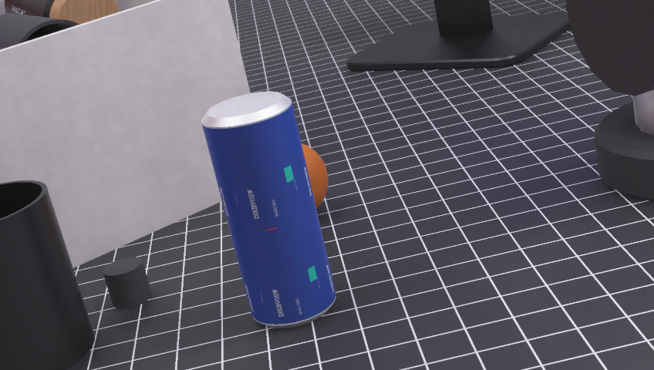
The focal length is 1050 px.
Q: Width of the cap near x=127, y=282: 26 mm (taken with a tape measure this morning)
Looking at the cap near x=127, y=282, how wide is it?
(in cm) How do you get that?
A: Physical size: about 2.6 cm (your figure)
No estimate is needed, so the answer is 2.6 cm.
